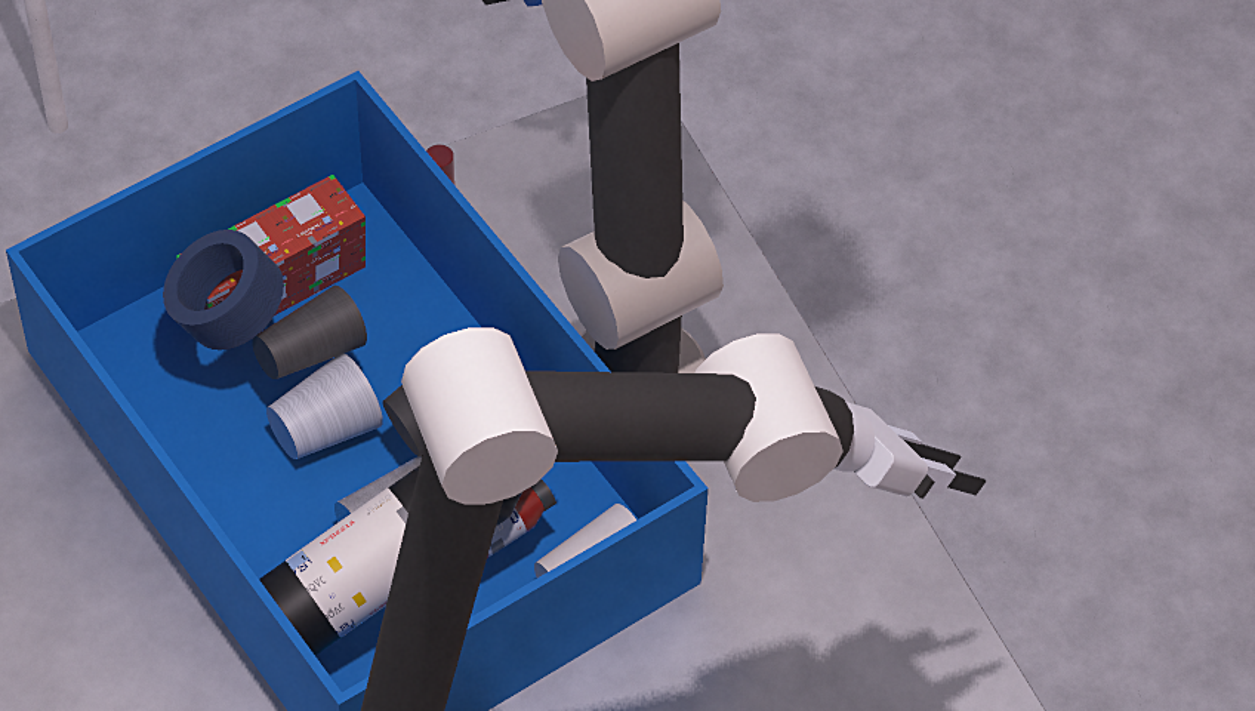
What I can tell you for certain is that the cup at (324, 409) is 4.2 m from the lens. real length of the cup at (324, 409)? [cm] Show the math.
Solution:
Depth ≈ 420.0 cm (from the question)
Edge pixels: (274, 433), (368, 386)
Span in the image = √((368 − 274)² + (433 − 386)²) = 105 px
Focal length ≈ 3300 px
Physical span = depth × span in the image ÷ focal length = 420.0 × 105 ÷ 3300 = 13.4 cm
